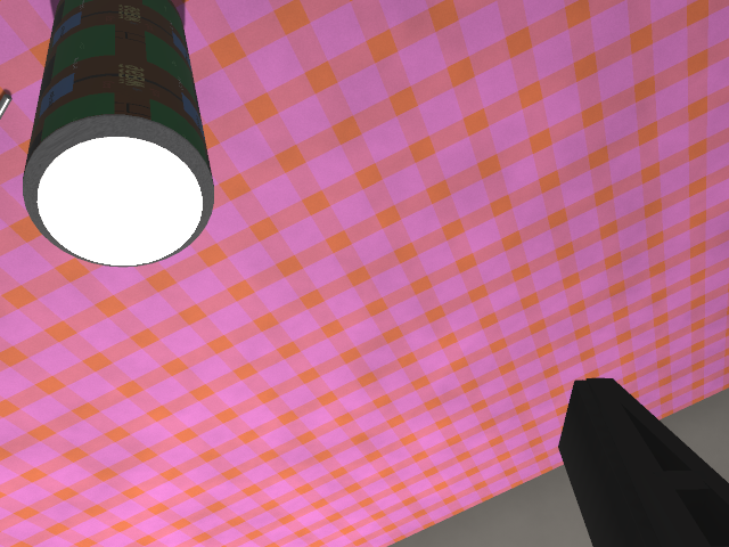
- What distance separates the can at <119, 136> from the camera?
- 176 millimeters.
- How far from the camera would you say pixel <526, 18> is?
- It's about 335 millimeters away.
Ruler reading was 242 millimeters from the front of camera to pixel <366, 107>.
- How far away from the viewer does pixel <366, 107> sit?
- 242 millimeters, going by the figure you gave.
